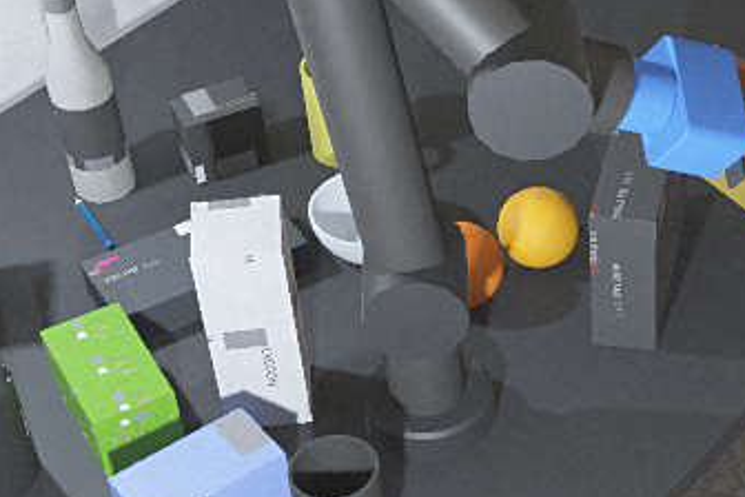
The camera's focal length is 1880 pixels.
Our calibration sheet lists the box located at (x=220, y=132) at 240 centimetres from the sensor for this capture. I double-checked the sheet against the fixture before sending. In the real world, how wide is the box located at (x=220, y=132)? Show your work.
Distance = 240.0 cm (as stated)
Opposite edges: (177, 144), (262, 118)
Span in pixels = √((262 − 177)² + (144 − 118)²) = 89 px
True span = distance × span in pixels / focal length = 240.0 × 89 / 1880 = 11.4 cm
